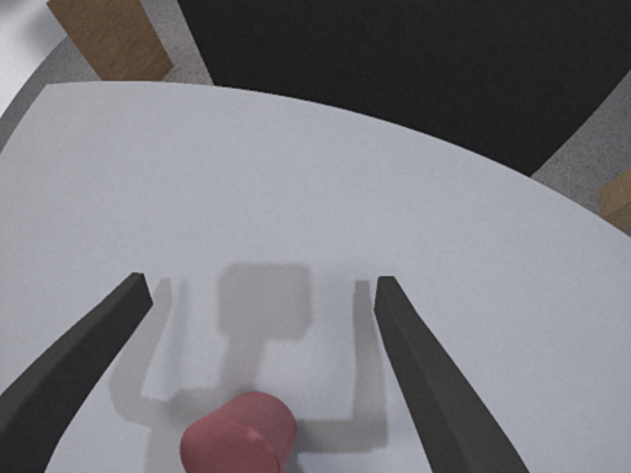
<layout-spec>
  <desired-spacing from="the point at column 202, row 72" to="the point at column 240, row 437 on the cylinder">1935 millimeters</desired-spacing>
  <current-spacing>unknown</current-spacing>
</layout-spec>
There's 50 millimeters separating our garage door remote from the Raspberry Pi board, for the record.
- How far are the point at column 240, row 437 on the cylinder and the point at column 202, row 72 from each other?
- Approximately 1706 millimeters
